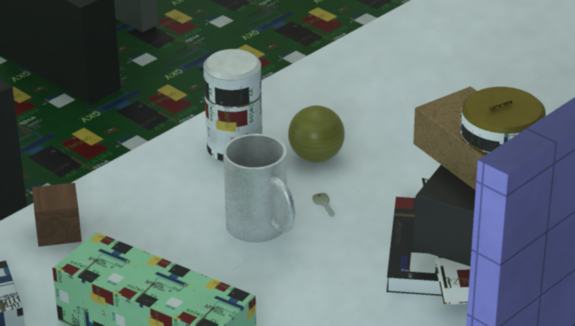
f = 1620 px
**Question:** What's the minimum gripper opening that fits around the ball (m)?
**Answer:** 0.07 m

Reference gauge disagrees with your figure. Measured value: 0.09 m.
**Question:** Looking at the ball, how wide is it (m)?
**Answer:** 0.09 m

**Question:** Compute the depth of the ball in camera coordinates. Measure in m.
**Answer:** 2.57 m

